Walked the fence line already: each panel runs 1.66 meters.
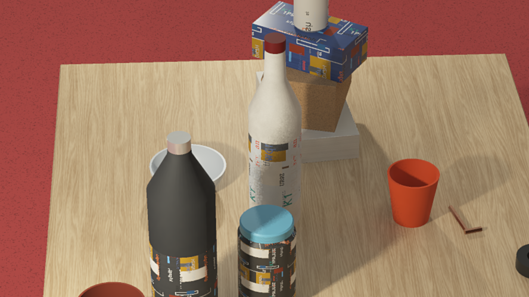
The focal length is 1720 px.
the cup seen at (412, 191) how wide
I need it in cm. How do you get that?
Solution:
Distance from the camera ≈ 250.5 cm
Endpoints: (389, 193), (435, 193)
Apparent size = 435 - 389 = 46 px
True size = distance from the camera · apparent size / focal length = 250.5 · 46 / 1720 = 6.7 cm
